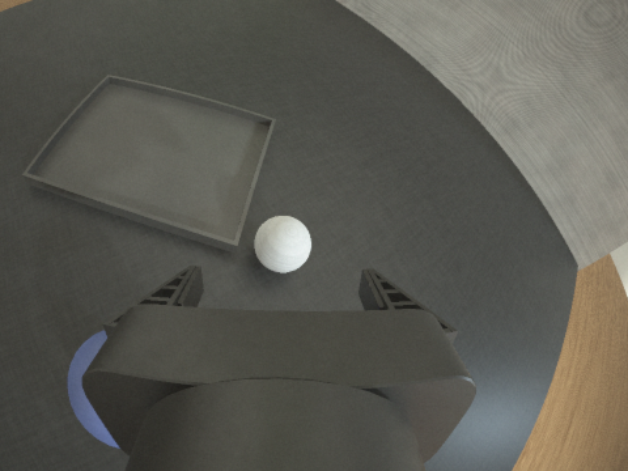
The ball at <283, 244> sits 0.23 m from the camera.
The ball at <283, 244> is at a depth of 0.23 m.
